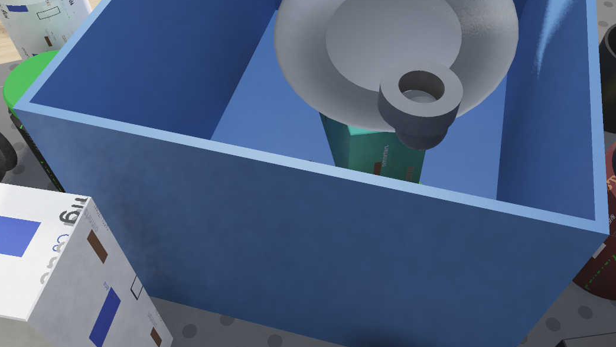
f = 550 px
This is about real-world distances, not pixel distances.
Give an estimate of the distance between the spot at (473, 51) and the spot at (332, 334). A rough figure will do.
26cm
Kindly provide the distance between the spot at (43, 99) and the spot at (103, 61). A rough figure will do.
6cm
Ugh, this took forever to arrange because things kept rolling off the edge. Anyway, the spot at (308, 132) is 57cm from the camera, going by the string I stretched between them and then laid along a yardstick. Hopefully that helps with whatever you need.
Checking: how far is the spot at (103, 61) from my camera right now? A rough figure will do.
35cm
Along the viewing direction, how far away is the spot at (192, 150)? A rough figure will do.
28cm
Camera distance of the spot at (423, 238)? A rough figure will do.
28cm
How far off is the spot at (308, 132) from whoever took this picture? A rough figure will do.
57cm
